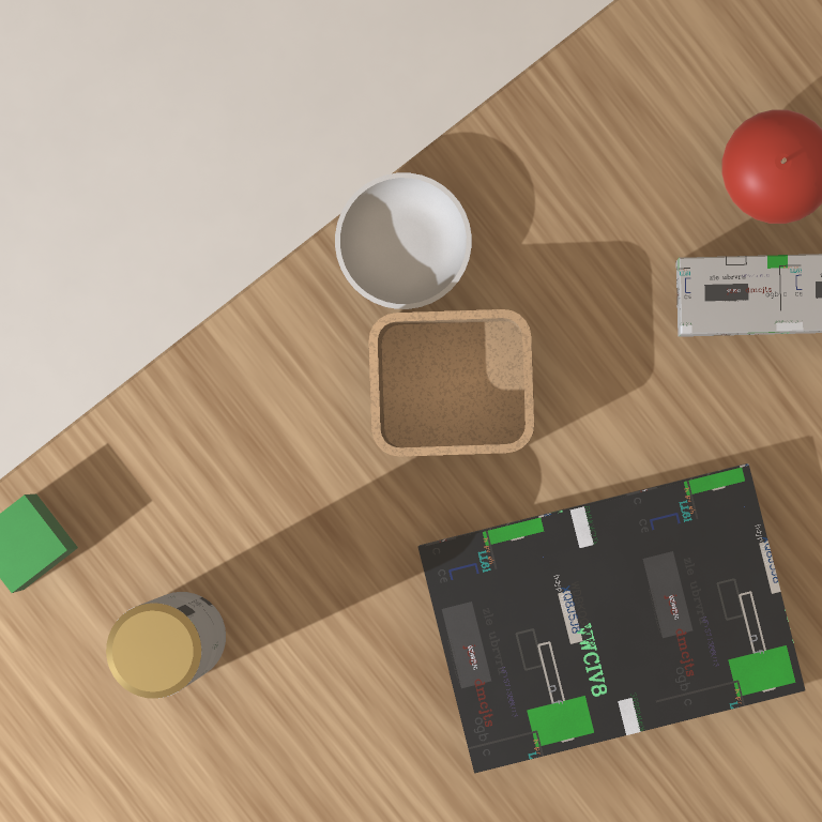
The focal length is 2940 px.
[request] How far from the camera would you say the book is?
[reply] 1.74m
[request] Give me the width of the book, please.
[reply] 0.14m
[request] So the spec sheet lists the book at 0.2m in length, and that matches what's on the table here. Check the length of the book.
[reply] 0.2m
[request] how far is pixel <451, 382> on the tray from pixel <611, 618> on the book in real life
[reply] 0.17m
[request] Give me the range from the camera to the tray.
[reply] 1.75m
